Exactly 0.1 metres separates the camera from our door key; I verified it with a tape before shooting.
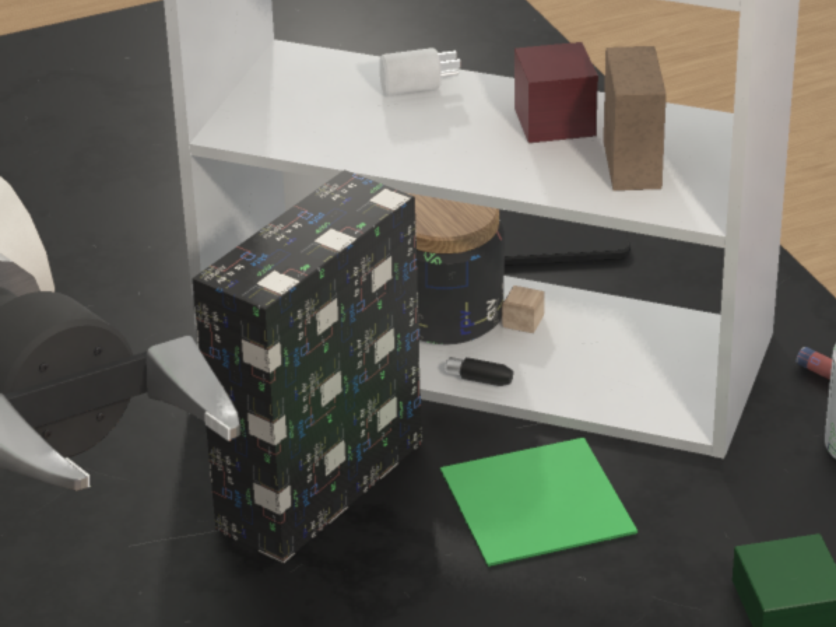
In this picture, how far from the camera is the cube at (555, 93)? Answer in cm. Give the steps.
Real size ≈ 6.1 cm
Edge pixels: (515, 96), (597, 88)
Apparent size = √((597 − 515)² + (96 − 88)²) = 82 px
Focal length ≈ 2420 px
Depth = focal length × real size ÷ apparent size = 2420 × 6.1 ÷ 82 = 180.0 cm
